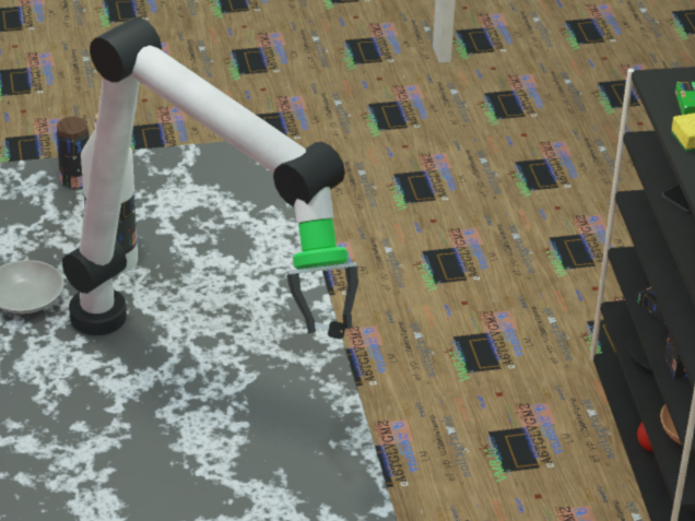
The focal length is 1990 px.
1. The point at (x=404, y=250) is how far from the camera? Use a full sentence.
In camera coordinates, the point at (x=404, y=250) has a depth of 474 cm.
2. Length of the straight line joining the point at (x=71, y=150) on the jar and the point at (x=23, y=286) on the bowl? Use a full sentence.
Going straight from the point at (x=71, y=150) on the jar to the point at (x=23, y=286) on the bowl covers 31 cm.
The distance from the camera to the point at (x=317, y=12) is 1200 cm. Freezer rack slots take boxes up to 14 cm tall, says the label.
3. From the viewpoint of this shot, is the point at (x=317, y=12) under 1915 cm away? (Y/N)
Y
